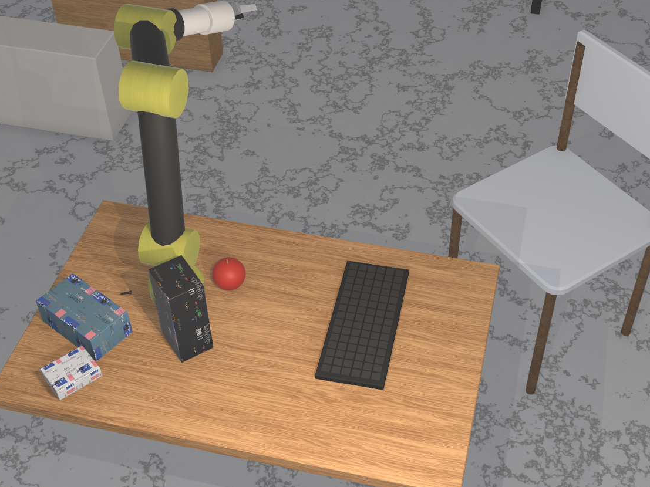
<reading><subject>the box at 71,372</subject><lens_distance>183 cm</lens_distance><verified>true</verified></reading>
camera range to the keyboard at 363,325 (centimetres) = 191
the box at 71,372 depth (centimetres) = 183
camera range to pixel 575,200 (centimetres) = 269
